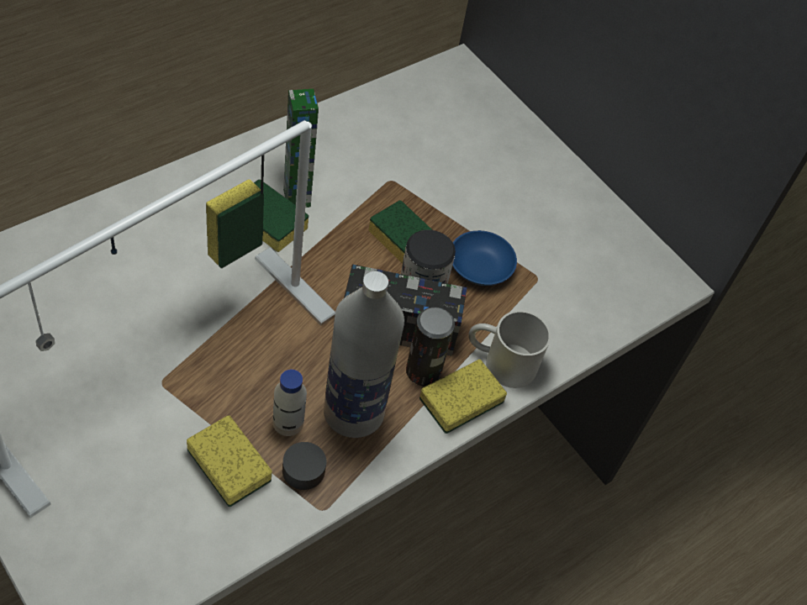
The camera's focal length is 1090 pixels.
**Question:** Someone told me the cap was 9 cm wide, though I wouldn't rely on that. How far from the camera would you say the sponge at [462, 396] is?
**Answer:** 157 cm

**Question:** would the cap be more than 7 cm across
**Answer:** no

